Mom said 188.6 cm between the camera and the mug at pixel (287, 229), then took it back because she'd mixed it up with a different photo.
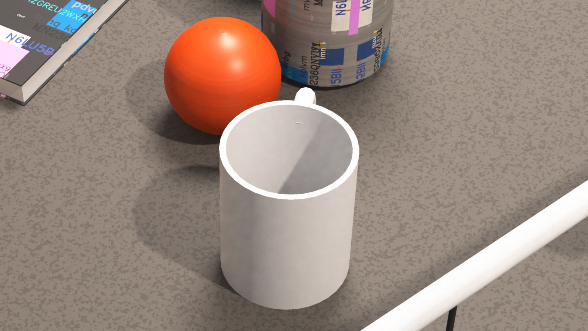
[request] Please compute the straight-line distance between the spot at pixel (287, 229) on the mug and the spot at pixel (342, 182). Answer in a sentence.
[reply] In the real scene, the spot at pixel (287, 229) on the mug and the spot at pixel (342, 182) are separated by 3.6 cm, point to point.
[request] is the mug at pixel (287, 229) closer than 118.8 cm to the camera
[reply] Yes.
